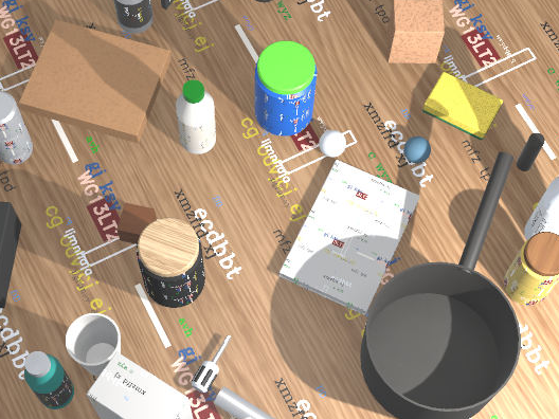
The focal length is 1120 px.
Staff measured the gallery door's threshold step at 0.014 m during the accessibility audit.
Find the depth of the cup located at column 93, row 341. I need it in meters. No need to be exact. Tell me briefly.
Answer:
The camera is 1.5 m from the cup located at column 93, row 341.
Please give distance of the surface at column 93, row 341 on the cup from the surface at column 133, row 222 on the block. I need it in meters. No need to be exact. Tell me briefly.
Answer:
That's roughly 0.2 m.
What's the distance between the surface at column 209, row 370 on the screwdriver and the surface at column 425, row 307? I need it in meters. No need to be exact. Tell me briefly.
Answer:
That's roughly 0.3 m.
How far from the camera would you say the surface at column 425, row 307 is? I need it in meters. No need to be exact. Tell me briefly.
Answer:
Estimated at 1.6 m.
